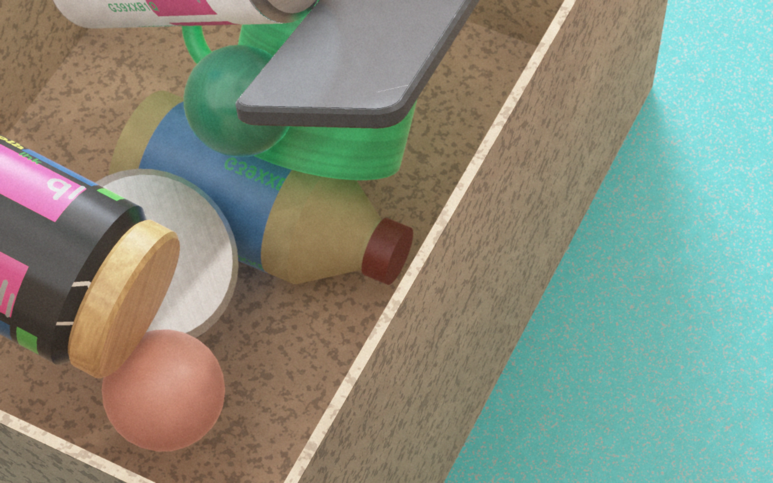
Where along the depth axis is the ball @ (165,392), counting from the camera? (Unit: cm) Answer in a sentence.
Along the camera's viewing axis, the ball @ (165,392) is 72.6 cm out.
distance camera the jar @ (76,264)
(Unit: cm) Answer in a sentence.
Seen from the camera, the jar @ (76,264) lies at a depth of 67.7 cm.
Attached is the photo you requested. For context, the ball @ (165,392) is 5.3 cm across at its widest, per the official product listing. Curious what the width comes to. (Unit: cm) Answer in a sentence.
The span of the ball @ (165,392) from edge to edge is 5.3 cm.
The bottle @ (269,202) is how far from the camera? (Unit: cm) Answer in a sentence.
The depth of the bottle @ (269,202) is 81.5 cm.
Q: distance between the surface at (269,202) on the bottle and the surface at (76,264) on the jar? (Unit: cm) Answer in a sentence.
A straight line from the surface at (269,202) on the bottle to the surface at (76,264) on the jar would be 15.2 cm long.
